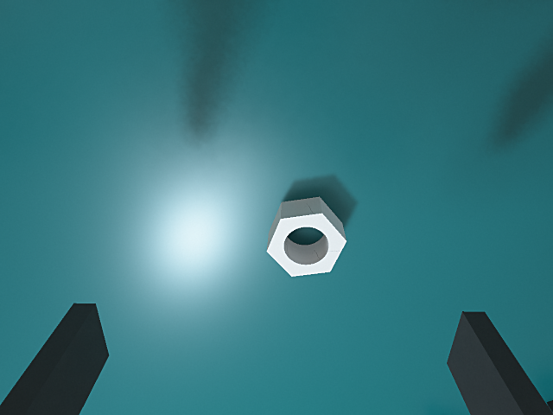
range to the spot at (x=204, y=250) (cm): 16
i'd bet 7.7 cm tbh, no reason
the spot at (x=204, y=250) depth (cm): 16
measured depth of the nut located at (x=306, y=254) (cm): 15.1
